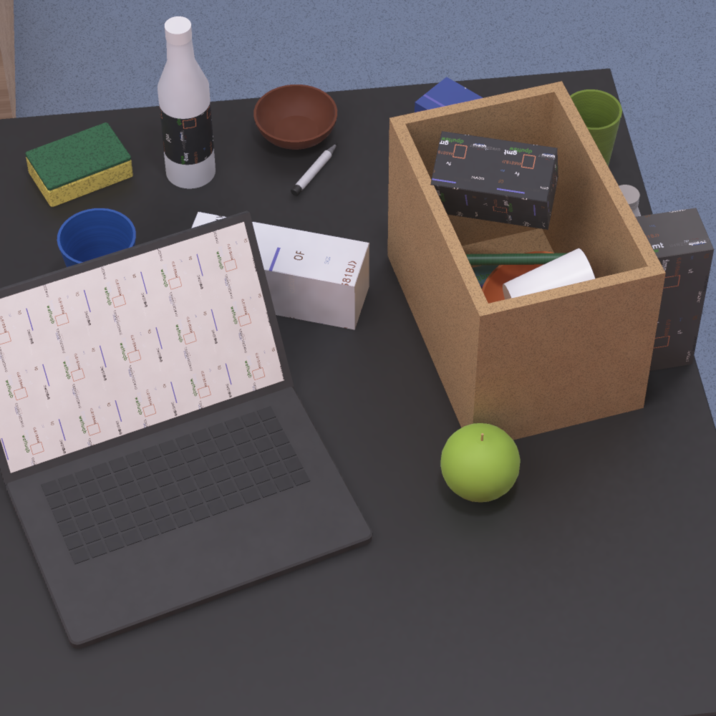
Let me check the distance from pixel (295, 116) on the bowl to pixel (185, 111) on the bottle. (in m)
0.21

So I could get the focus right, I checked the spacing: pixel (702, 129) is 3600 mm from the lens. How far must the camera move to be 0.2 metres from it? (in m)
3.4

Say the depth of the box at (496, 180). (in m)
2.17

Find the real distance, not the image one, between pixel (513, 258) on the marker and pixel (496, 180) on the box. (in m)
0.1

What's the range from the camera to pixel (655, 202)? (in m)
3.49

